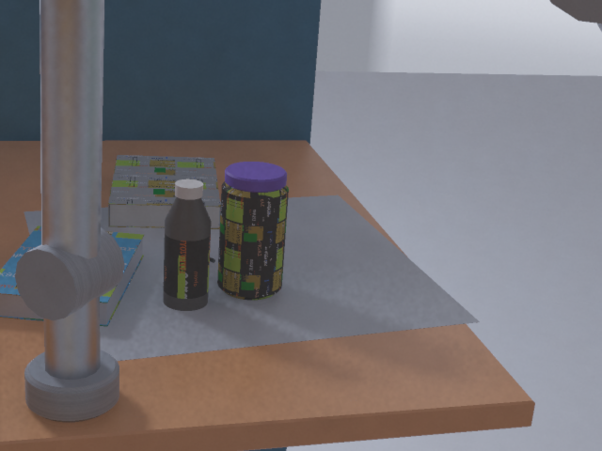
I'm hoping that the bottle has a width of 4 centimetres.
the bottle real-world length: 14.5 centimetres
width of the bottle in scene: 4.9 centimetres
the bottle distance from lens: 103.6 centimetres
